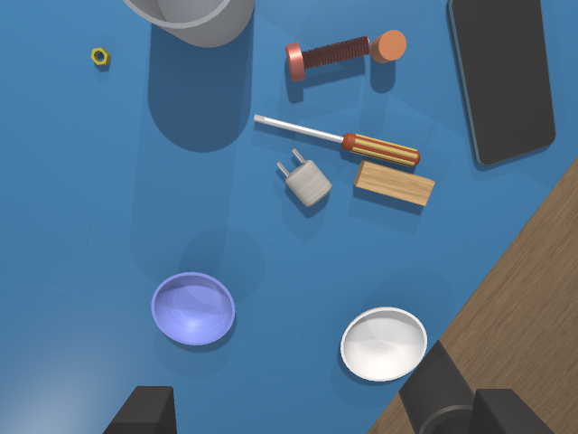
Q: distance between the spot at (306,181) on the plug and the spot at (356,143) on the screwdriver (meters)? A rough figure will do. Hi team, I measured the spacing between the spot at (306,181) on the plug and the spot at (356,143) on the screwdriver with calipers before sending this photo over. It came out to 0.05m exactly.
The segment joining the spot at (306,181) on the plug and the spot at (356,143) on the screwdriver has a length of 0.05m.
